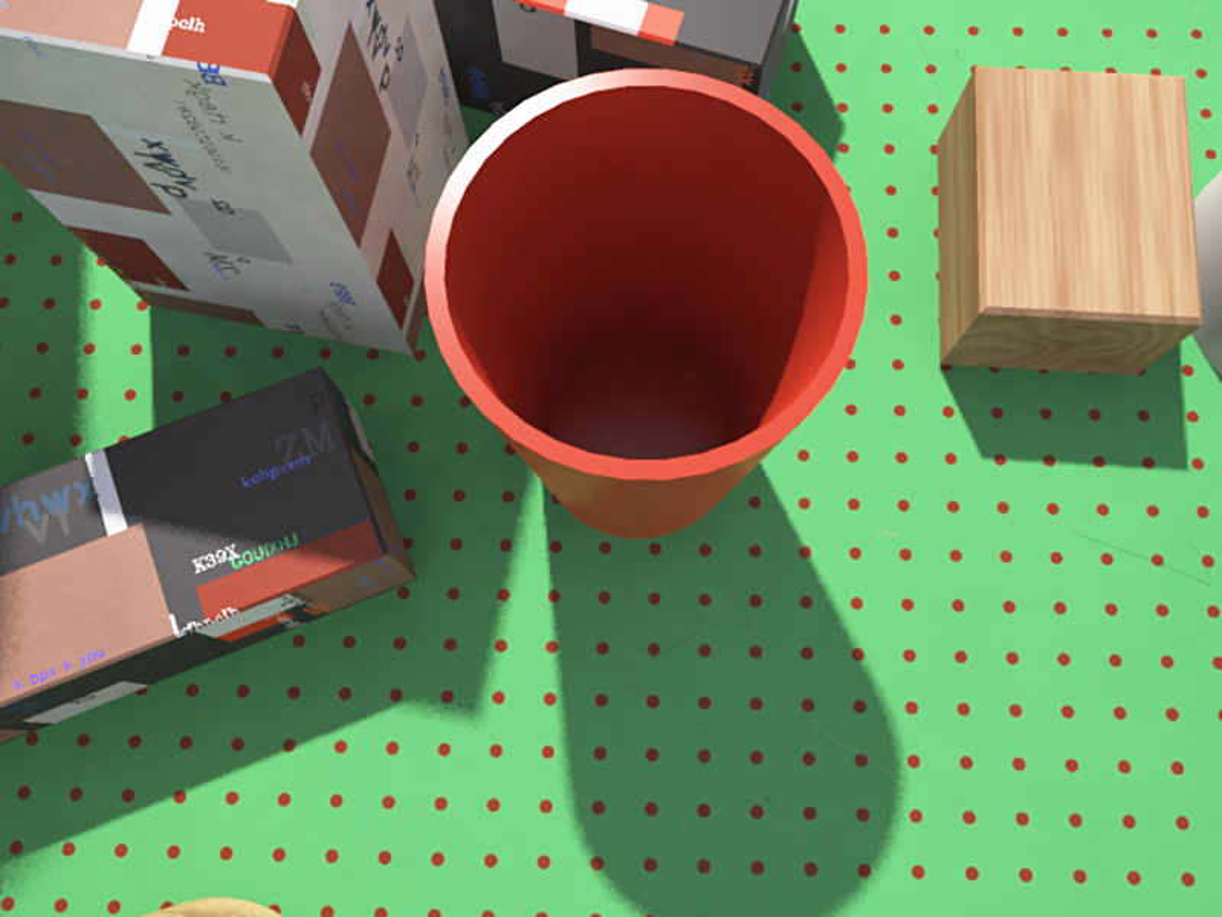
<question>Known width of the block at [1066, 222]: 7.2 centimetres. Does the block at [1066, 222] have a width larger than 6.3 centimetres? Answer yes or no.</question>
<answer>yes</answer>
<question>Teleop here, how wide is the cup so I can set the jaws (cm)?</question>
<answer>8.7 centimetres wide.</answer>
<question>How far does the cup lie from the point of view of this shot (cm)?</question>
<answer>It's 31.9 centimetres away.</answer>
